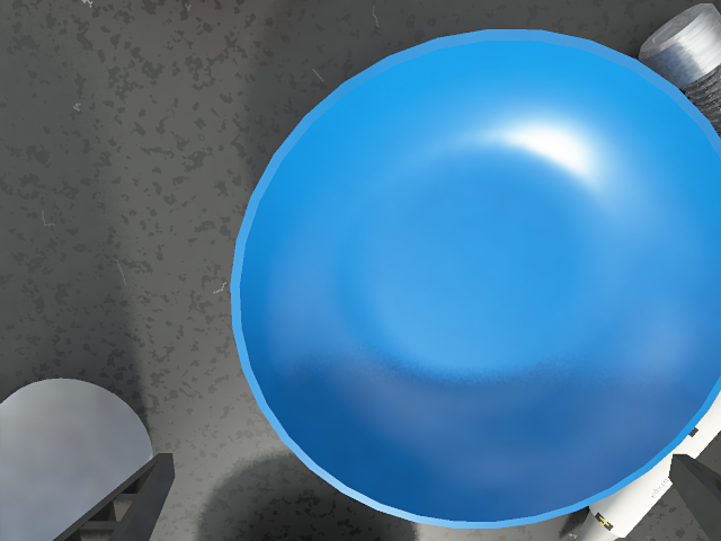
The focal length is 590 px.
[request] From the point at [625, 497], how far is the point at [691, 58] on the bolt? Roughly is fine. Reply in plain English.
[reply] The vector from the point at [691, 58] on the bolt to the point at [625, 497] has a length of 17 cm.
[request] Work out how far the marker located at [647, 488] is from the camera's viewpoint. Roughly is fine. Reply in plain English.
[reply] The camera sees the marker located at [647, 488] at a depth of 23 cm.
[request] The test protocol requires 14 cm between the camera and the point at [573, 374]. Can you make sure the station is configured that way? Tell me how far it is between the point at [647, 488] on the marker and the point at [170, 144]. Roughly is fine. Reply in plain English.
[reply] Straight-line distance, the point at [647, 488] on the marker to the point at [170, 144]: 23 cm.
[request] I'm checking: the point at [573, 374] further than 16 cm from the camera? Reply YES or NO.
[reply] YES
